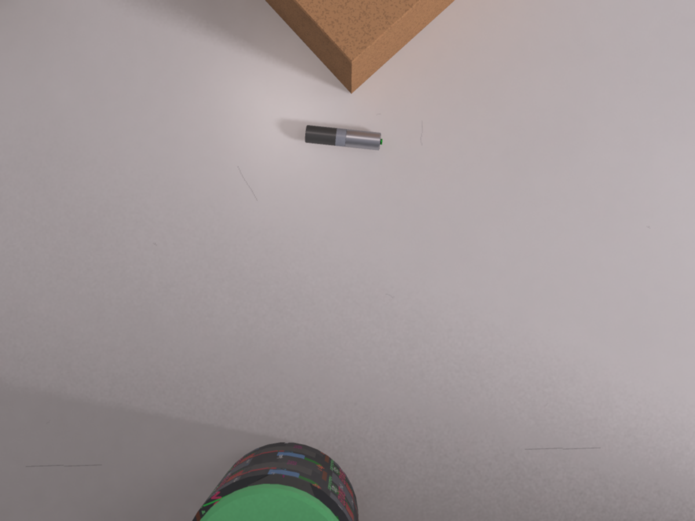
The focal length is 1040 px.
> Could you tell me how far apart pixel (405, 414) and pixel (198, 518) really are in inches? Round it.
approx. 7 in
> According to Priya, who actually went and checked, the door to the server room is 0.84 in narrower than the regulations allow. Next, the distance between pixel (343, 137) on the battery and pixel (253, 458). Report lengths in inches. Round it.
approx. 8 in
